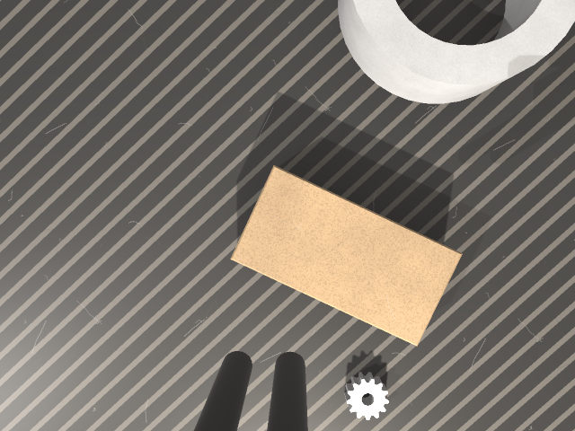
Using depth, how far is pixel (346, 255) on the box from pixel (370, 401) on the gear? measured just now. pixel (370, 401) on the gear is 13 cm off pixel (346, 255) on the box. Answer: 13 cm.
